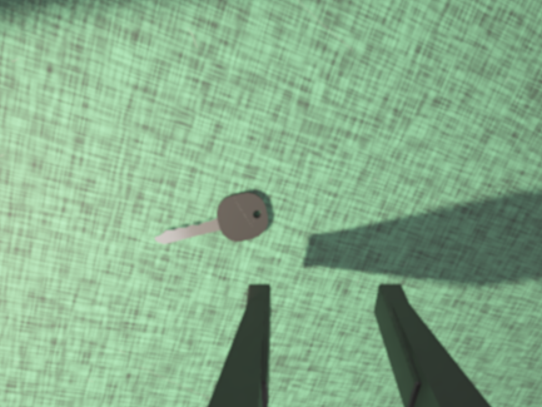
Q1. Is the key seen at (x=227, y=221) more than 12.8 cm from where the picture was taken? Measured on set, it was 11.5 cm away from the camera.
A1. no

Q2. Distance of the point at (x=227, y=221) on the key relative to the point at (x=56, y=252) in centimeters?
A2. 5.7 cm

